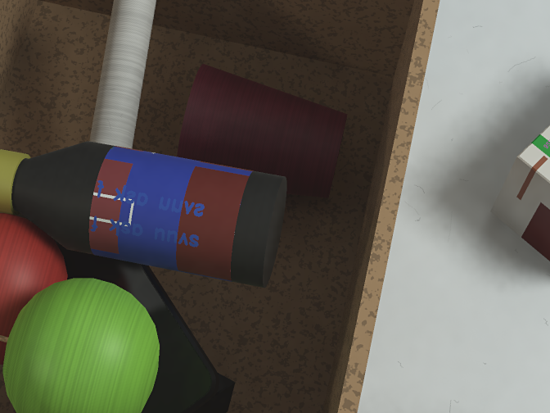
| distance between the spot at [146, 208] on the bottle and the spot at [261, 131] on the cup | 176 millimetres |
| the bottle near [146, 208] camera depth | 563 millimetres |
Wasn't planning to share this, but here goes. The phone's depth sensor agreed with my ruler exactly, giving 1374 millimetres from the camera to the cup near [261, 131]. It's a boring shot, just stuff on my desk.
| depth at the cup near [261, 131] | 1374 millimetres |
